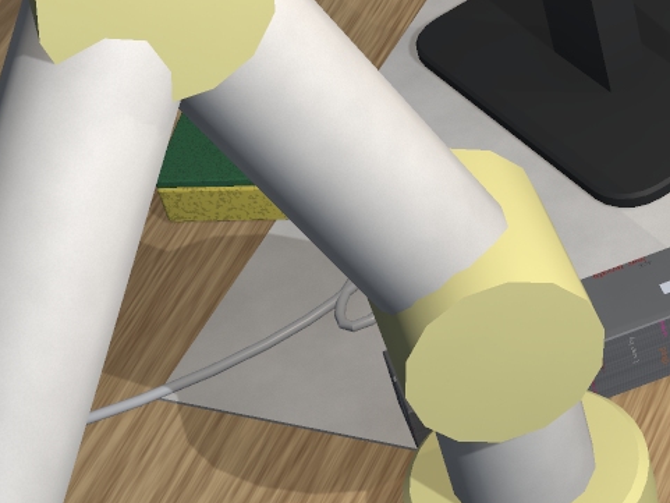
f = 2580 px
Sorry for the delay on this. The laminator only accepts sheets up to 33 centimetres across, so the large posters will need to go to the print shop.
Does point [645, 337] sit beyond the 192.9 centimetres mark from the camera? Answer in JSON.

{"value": false}

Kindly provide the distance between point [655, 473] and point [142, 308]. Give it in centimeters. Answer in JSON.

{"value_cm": 32}

